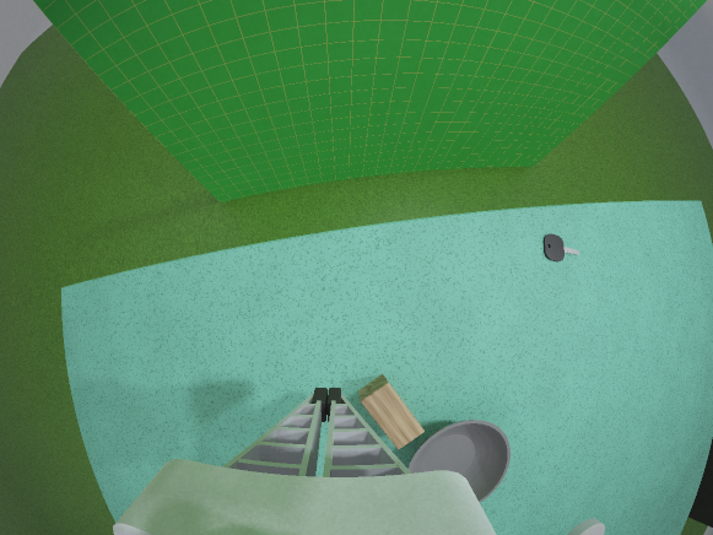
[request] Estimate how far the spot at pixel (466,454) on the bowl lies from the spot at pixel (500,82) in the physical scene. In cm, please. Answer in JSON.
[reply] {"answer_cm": 68.7}
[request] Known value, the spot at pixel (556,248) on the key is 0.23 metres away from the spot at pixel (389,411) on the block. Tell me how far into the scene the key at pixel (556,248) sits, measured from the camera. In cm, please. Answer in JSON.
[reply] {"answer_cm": 25.2}
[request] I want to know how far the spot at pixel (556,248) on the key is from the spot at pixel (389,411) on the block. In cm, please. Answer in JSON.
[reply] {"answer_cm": 23}
